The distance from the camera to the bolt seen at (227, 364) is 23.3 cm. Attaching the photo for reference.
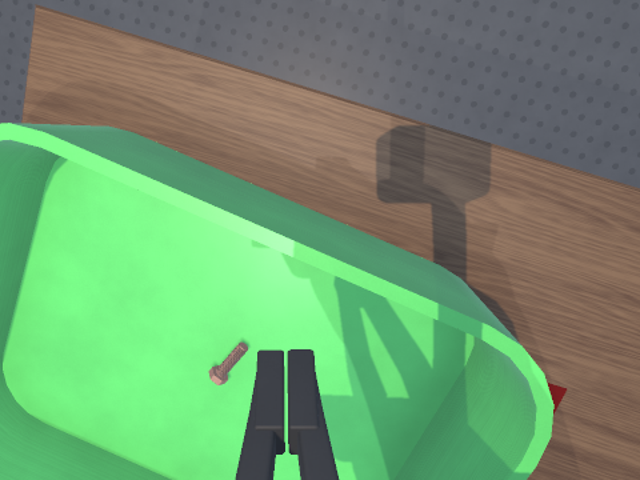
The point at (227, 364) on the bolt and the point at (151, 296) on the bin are 5.8 cm apart.
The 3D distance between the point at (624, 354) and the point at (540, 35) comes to 63.7 cm.
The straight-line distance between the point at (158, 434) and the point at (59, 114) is 19.8 cm.
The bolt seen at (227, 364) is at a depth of 23.3 cm.
